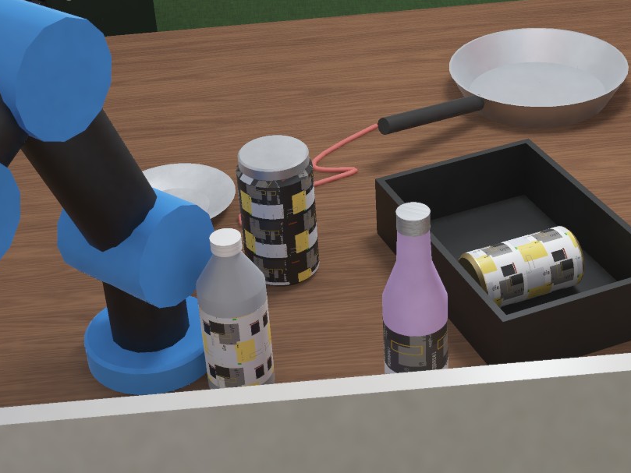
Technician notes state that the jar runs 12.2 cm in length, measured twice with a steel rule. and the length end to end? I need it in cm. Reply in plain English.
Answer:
The overall length of the jar works out to 12.2 cm.
